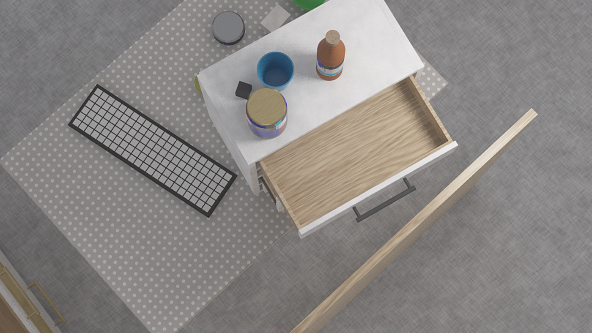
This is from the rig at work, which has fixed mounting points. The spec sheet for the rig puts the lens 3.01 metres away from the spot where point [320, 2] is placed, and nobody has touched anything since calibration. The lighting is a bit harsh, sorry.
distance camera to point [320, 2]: 3.01 metres.
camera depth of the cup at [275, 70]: 2.56 metres.
